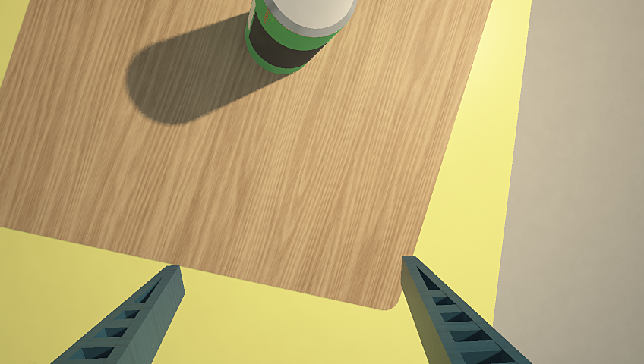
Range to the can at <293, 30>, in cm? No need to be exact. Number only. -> 23
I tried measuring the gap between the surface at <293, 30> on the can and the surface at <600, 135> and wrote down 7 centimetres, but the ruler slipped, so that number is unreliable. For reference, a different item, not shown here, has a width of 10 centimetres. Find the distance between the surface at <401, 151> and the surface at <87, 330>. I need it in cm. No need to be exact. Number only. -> 34
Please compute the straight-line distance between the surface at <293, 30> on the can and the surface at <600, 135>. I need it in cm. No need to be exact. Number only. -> 184
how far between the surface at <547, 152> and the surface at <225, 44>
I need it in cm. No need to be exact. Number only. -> 156
